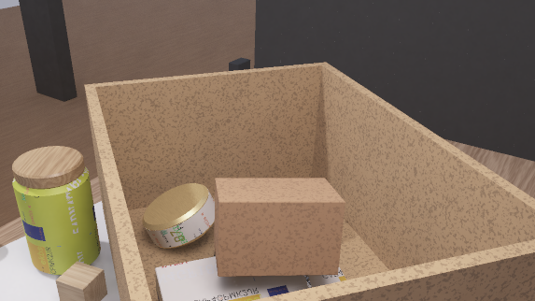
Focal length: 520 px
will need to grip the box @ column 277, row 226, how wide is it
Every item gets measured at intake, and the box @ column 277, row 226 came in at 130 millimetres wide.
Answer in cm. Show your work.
Real size ≈ 13.0 cm, as given
Answer: 13.0 cm
